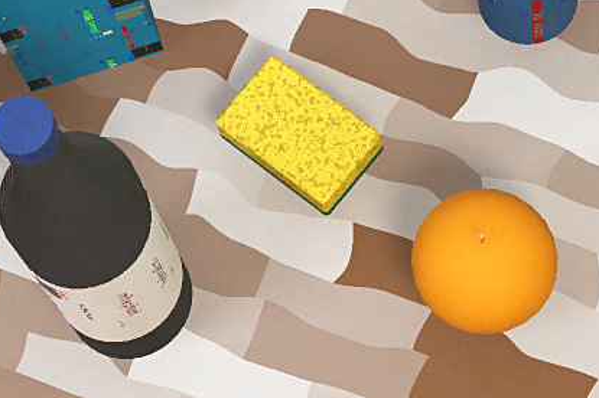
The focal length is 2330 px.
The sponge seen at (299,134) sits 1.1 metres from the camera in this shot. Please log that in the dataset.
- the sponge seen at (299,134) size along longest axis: 0.07 metres
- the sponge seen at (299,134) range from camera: 1.1 metres
